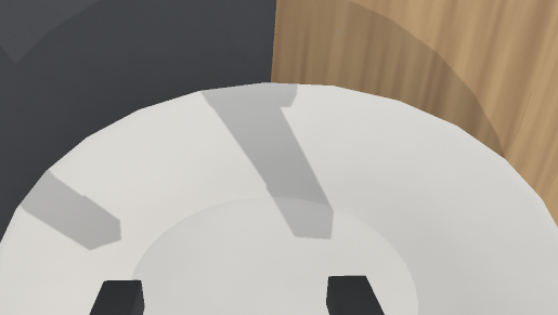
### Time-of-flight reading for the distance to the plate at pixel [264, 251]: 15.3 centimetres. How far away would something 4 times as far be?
61.2 centimetres

